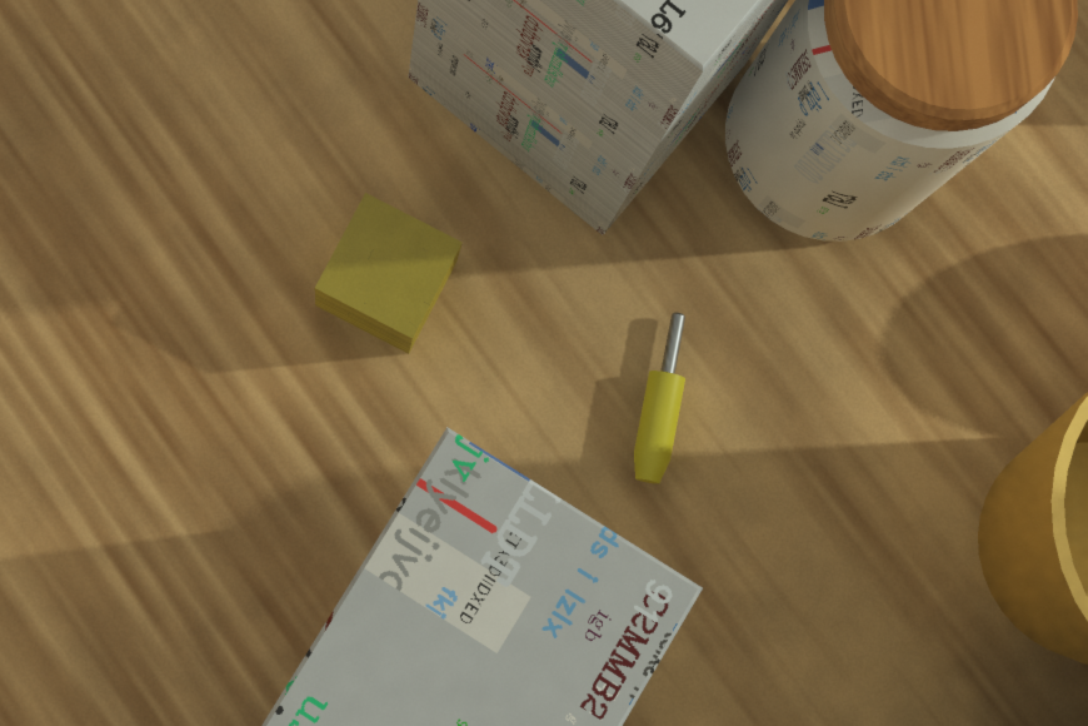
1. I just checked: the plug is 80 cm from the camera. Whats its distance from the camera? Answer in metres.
0.8 m
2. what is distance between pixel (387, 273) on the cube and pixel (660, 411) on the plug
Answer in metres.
approx. 0.11 m
